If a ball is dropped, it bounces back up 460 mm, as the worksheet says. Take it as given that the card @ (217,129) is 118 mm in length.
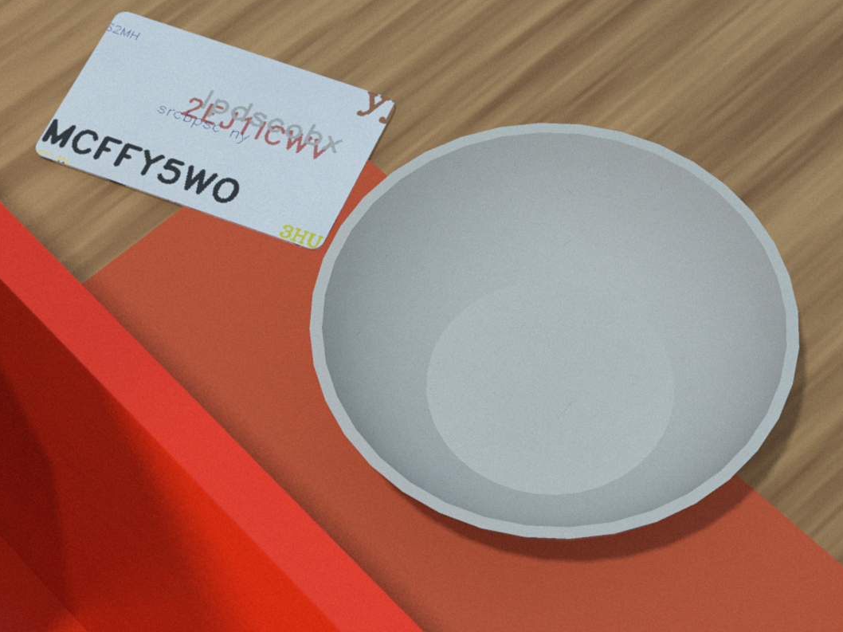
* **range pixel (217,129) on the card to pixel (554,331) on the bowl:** 156 mm
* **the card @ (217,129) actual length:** 118 mm
